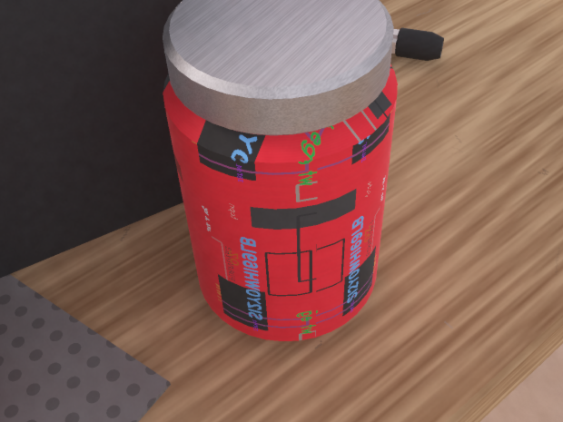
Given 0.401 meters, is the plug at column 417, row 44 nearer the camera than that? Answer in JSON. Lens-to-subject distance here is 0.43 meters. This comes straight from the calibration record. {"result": false}
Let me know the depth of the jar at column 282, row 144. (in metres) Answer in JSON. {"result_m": 0.218}
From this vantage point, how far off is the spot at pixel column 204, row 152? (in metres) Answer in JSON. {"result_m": 0.226}
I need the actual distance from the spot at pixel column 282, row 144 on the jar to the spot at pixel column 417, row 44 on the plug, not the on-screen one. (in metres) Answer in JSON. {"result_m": 0.243}
